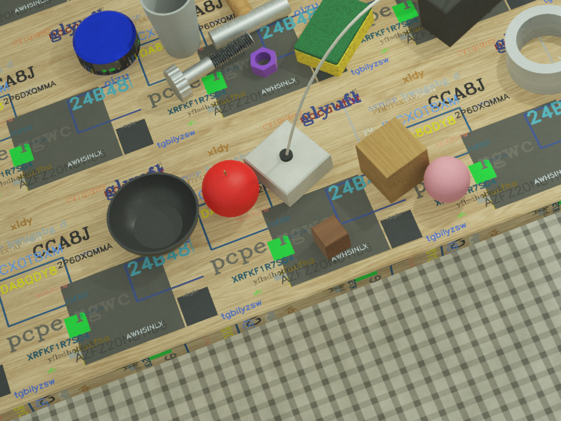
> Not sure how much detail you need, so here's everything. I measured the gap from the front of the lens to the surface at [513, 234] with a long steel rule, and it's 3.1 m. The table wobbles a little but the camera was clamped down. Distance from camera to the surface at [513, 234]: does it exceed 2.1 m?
yes
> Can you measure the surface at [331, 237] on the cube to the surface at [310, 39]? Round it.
0.3 m
